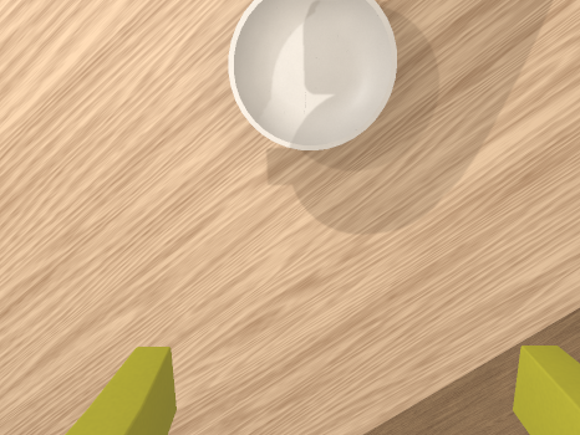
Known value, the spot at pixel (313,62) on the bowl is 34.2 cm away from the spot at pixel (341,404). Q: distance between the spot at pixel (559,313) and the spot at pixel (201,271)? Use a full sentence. The straight-line distance between the spot at pixel (559,313) and the spot at pixel (201,271) is 34.3 cm.
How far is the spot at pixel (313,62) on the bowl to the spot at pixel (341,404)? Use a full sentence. The 3D distance between the spot at pixel (313,62) on the bowl and the spot at pixel (341,404) comes to 34.2 cm.
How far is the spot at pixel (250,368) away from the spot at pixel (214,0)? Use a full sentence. As the crow flies, the spot at pixel (250,368) to the spot at pixel (214,0) is 34.1 cm.
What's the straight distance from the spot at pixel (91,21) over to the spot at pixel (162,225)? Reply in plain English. Straight-line distance, the spot at pixel (91,21) to the spot at pixel (162,225): 17.6 cm.
